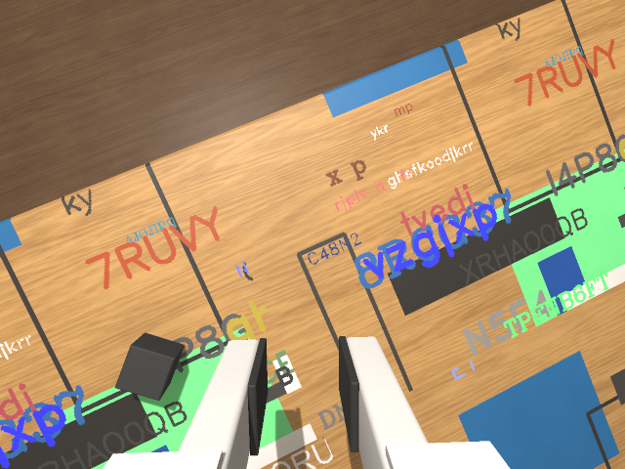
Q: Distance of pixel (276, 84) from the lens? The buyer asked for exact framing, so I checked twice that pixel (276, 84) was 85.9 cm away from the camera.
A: 85.9 cm
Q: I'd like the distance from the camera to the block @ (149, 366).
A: 20 cm
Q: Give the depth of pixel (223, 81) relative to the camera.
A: 84.3 cm
